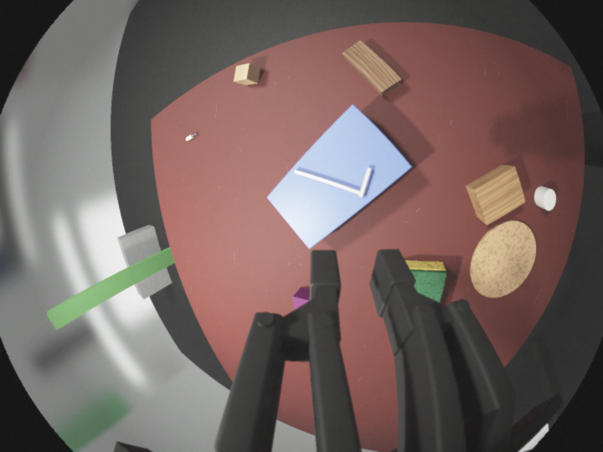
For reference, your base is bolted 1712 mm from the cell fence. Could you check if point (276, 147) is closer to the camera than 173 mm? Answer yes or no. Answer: no
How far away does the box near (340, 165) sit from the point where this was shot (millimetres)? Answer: 177 mm
